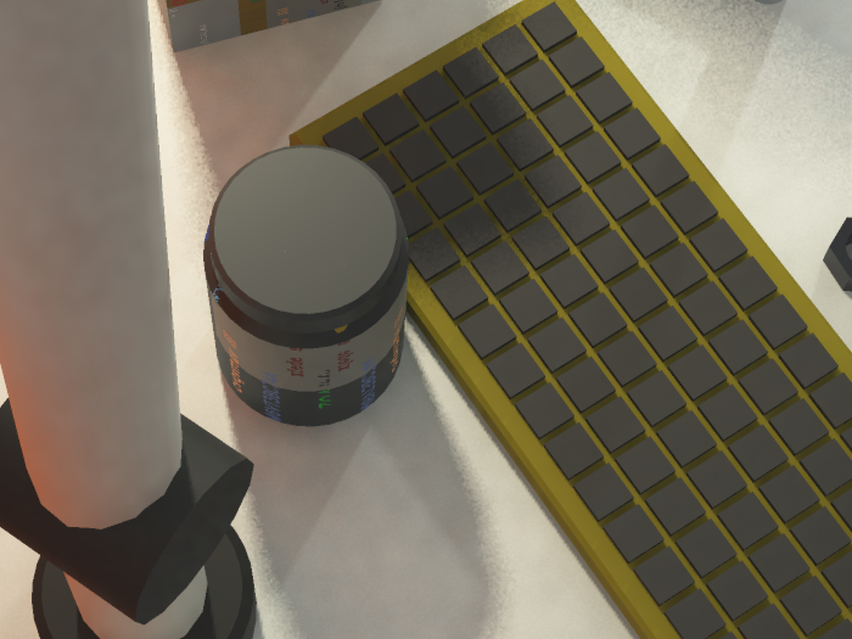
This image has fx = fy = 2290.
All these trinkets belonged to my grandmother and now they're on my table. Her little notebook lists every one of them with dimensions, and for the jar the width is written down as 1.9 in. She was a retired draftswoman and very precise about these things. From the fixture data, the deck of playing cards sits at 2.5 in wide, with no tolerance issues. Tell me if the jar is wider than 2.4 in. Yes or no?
no
